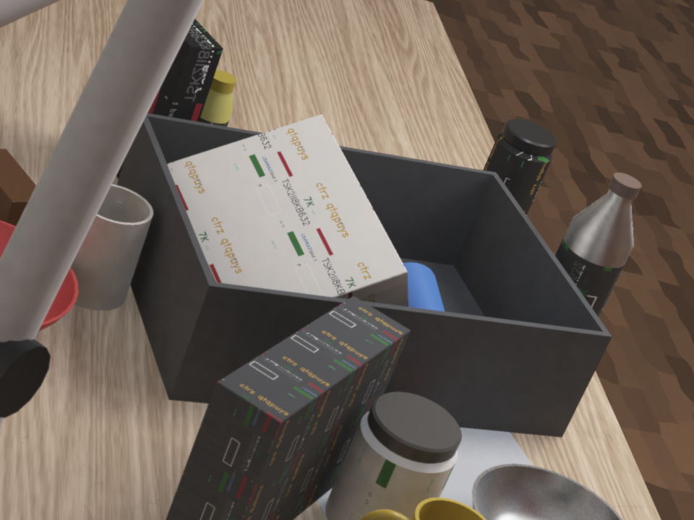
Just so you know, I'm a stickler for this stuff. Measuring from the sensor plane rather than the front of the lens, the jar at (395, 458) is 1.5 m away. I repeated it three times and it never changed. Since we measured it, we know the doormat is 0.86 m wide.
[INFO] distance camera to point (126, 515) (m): 1.5
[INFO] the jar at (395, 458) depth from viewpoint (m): 1.5
